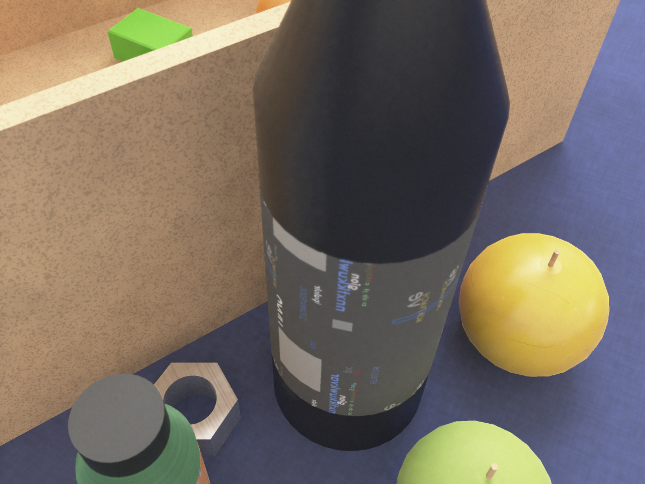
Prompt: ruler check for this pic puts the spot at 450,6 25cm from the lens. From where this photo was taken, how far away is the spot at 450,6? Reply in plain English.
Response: Seen from the camera, the spot at 450,6 lies at a depth of 25cm.

